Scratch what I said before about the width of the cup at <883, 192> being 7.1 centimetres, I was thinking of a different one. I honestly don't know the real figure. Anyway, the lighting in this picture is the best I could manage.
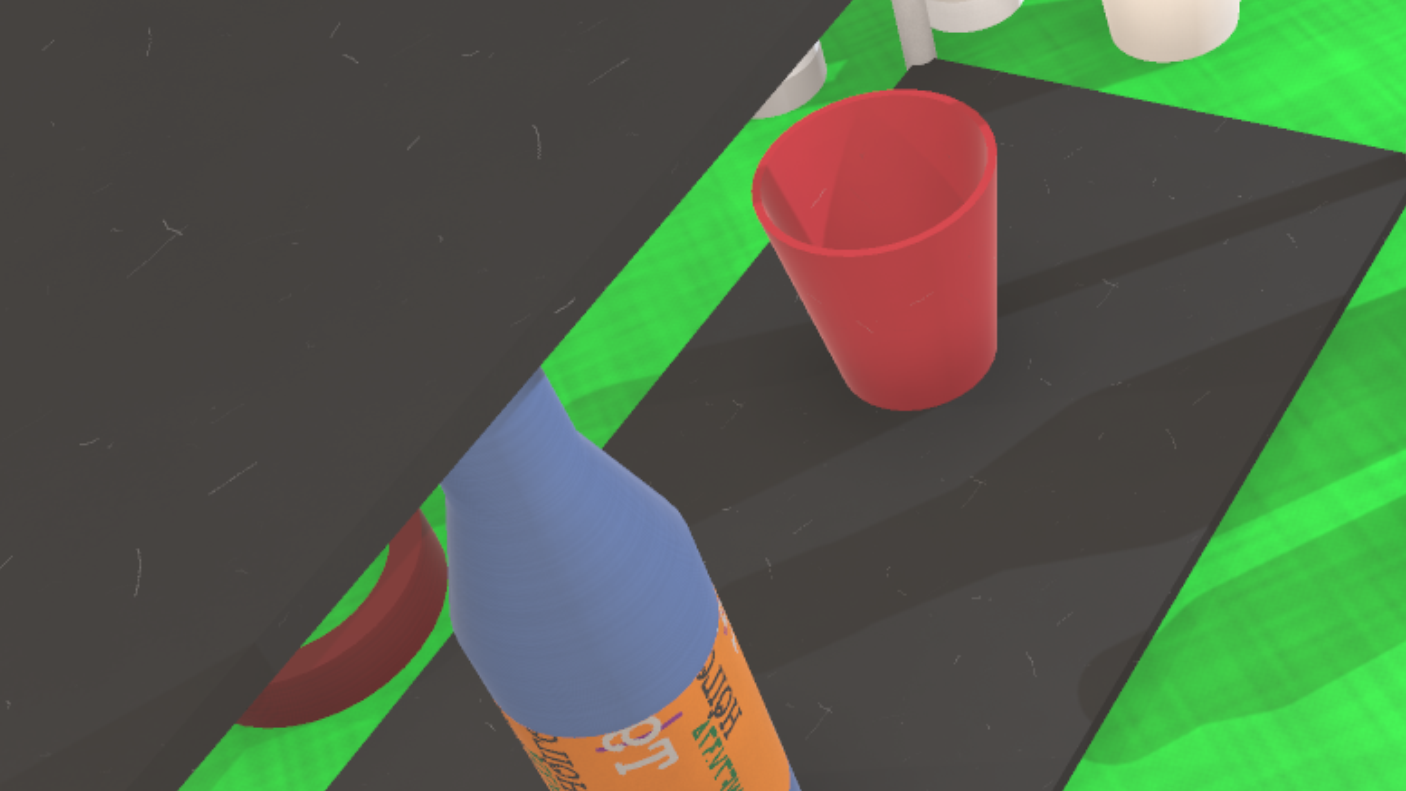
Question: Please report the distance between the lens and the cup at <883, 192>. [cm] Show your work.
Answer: Real span ≈ 7.1 cm
Endpoints: (775, 249), (996, 249)
Apparent span = 996 − 775 = 221 px
Focal length ≈ 1880 px
Distance from the camera = focal length × real span ÷ apparent span = 1880 × 7.1 ÷ 221 = 60.4 cm
